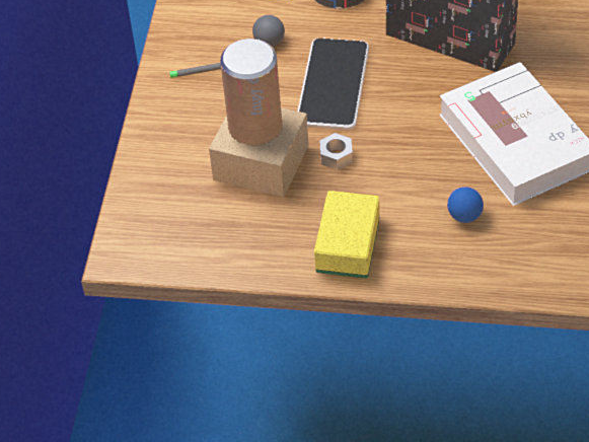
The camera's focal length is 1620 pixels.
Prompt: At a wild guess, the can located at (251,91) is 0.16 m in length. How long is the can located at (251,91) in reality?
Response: 0.13 m

